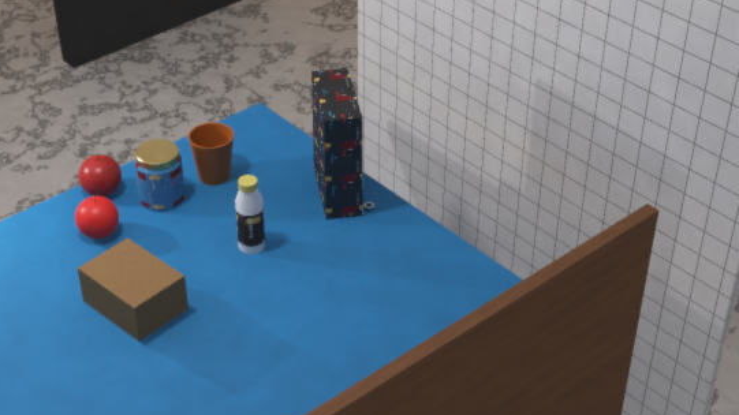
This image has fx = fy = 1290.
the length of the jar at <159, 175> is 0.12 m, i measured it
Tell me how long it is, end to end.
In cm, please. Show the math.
Physical size = 12.0 cm, as given
No estimate is needed, so the answer is 12.0 cm.
